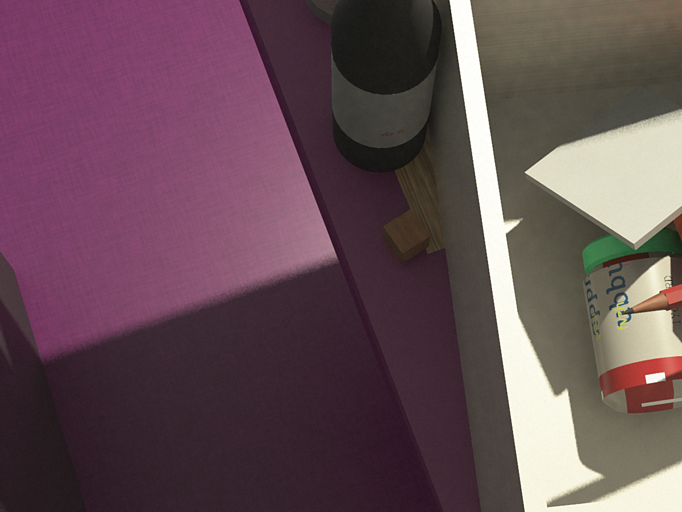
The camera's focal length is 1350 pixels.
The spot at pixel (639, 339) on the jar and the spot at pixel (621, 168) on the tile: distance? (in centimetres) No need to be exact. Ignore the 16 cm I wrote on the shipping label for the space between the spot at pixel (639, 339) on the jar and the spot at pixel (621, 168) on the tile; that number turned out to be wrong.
10 cm
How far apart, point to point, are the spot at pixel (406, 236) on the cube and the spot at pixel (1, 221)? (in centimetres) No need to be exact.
That's roughly 94 cm.
